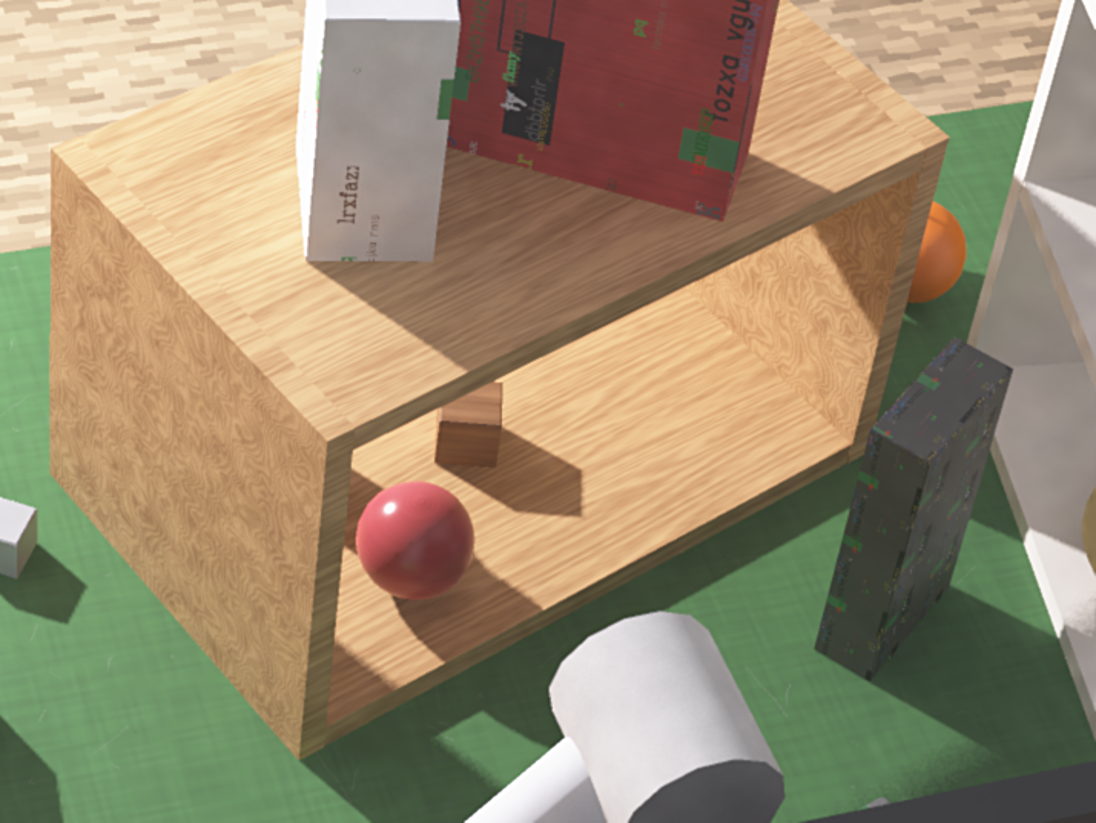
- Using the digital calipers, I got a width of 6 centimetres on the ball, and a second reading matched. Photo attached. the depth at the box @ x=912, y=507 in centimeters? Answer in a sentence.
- That's 168 centimetres.
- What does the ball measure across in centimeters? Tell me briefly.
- 6 centimetres
